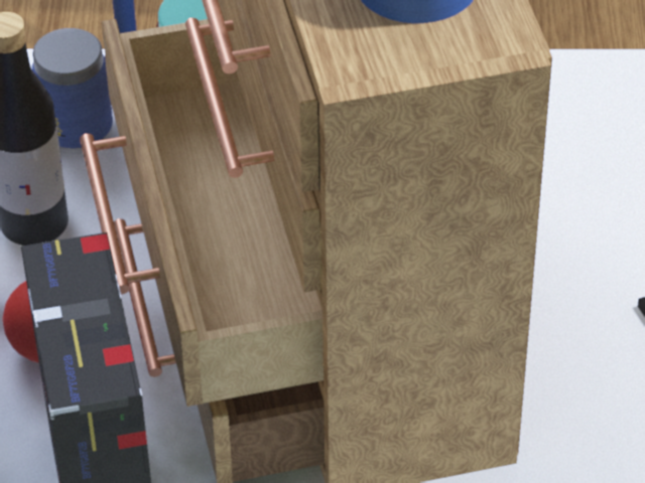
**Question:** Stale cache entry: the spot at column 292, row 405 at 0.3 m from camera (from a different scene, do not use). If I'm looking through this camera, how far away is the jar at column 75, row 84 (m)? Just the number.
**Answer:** 2

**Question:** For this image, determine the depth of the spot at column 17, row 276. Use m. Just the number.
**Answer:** 2

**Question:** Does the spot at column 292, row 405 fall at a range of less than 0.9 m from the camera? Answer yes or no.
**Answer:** no

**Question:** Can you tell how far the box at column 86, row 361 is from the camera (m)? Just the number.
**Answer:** 1.7

